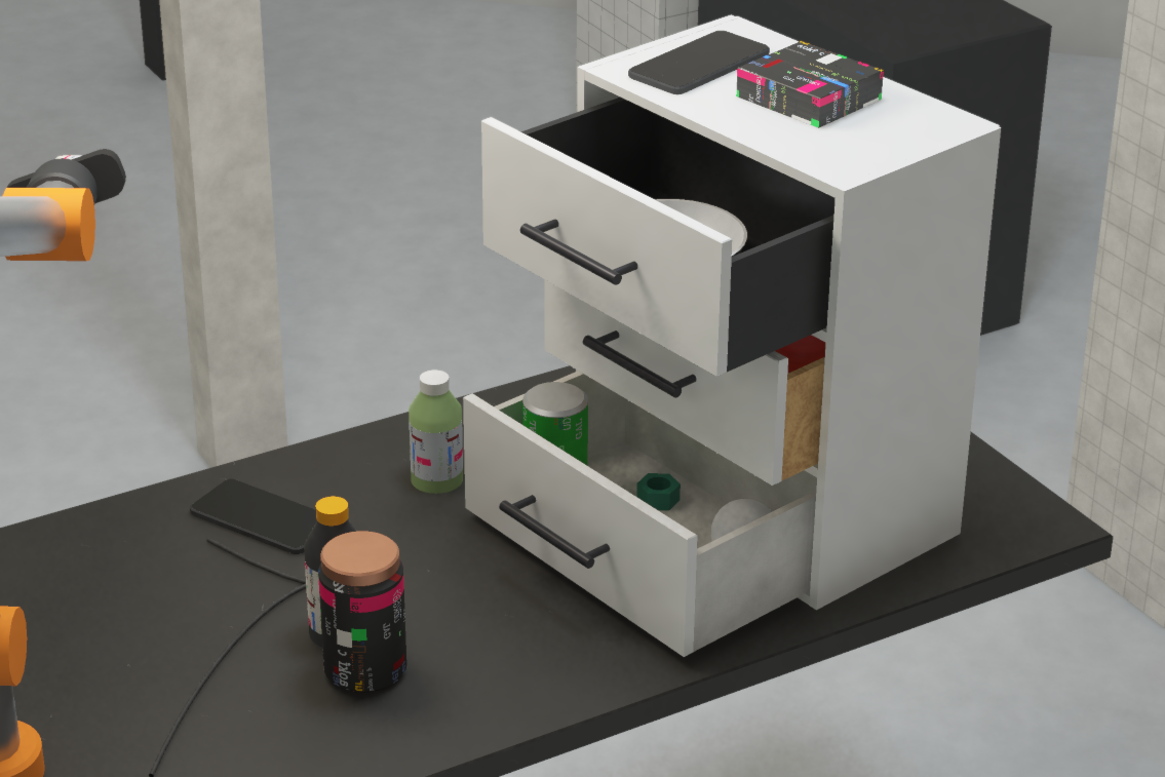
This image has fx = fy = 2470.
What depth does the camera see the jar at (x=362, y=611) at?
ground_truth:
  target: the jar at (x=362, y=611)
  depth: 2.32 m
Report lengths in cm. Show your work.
Distance: about 232.0 cm (given)
Answer: 232.0 cm
